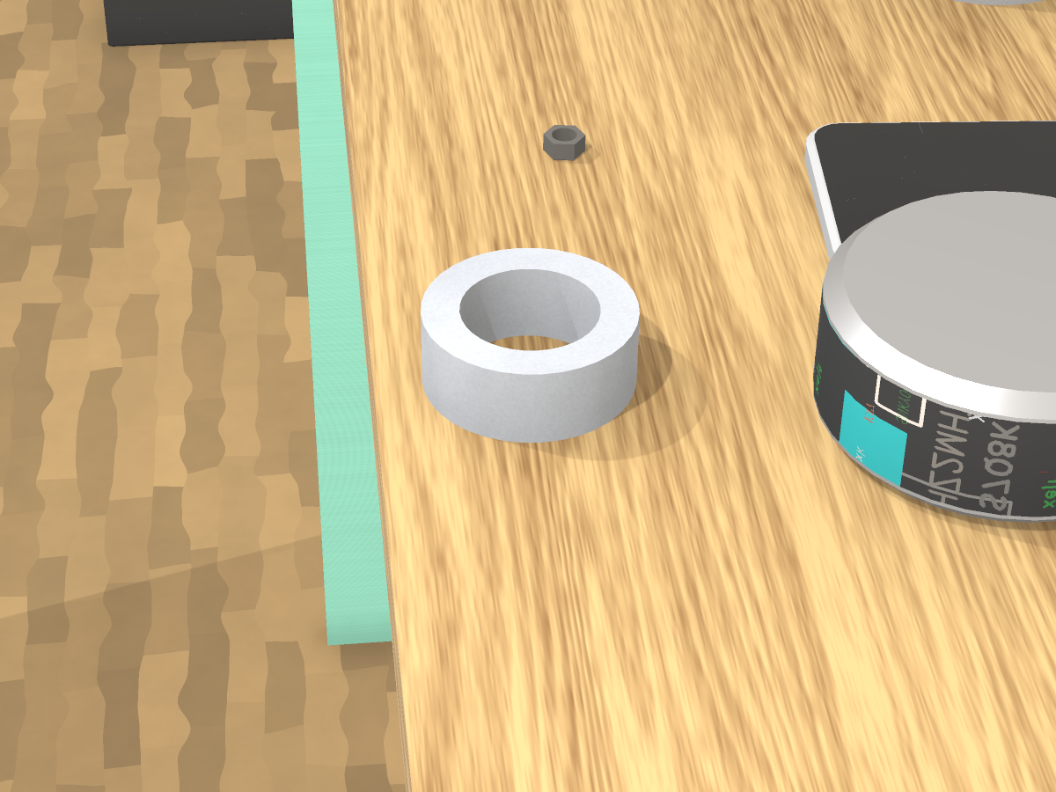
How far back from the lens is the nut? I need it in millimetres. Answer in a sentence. Seen from the camera, the nut lies at a depth of 623 millimetres.
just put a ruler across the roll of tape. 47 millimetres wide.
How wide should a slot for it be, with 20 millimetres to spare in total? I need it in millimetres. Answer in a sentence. Going by the figure you gave, it's 67 millimetres.
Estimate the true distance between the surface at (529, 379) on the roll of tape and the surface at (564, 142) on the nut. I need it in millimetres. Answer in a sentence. A straight line from the surface at (529, 379) on the roll of tape to the surface at (564, 142) on the nut would be 118 millimetres long.
